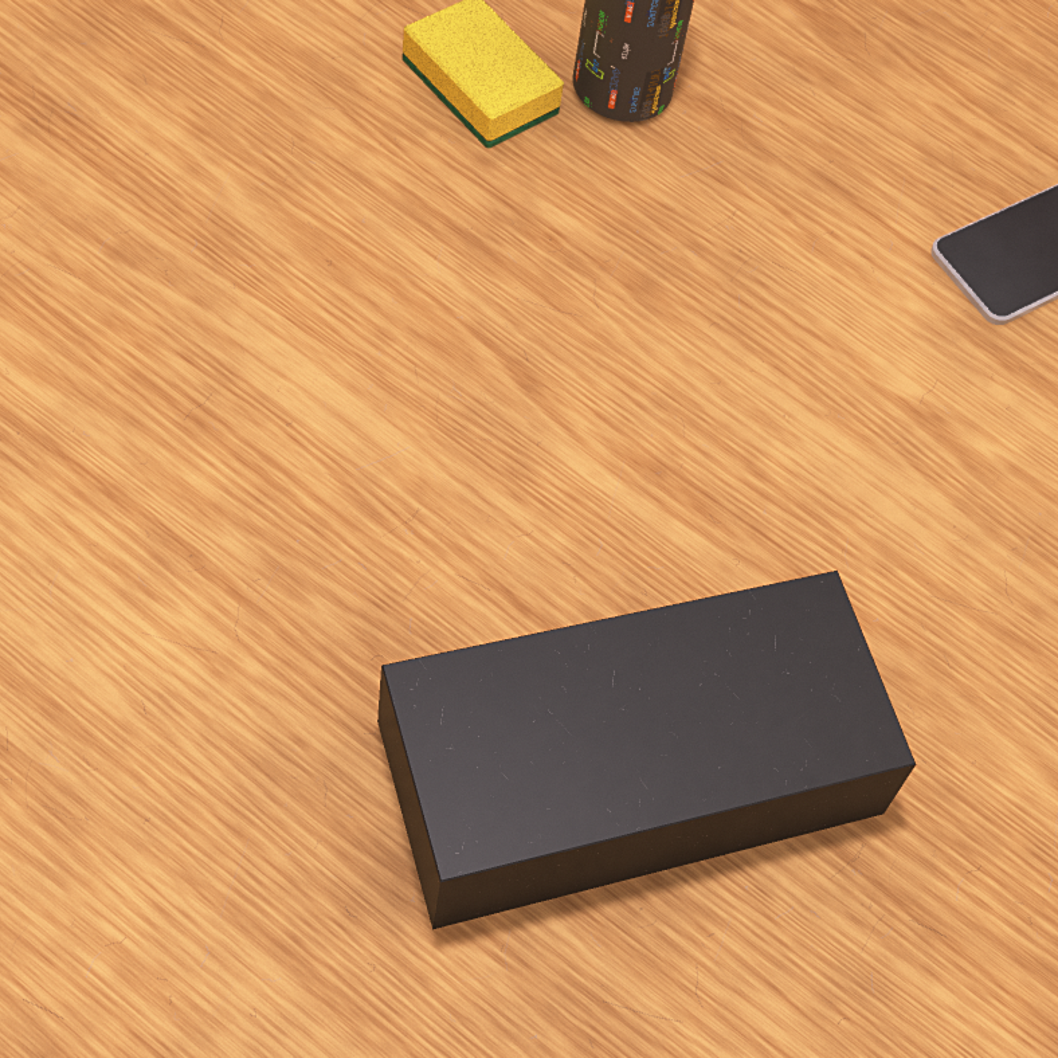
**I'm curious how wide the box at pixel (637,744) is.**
about 12.9 centimetres

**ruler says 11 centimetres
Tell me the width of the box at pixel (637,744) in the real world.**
11 centimetres

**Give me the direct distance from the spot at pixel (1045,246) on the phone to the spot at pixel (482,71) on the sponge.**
about 32.1 centimetres

